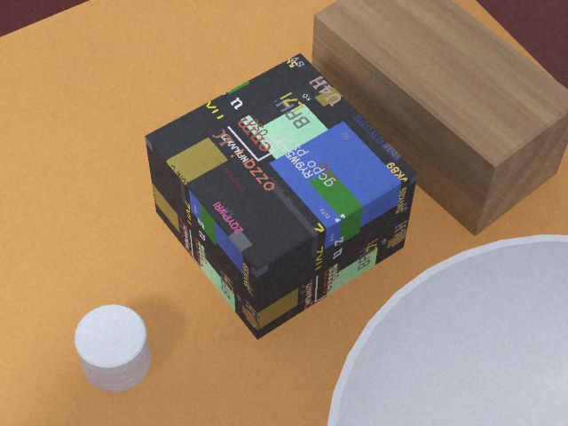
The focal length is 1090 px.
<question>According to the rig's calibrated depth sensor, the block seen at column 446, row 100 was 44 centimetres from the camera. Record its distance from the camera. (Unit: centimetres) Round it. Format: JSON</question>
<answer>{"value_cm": 44}</answer>
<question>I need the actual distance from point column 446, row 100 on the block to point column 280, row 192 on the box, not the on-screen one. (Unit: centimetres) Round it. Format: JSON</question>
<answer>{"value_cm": 8}</answer>
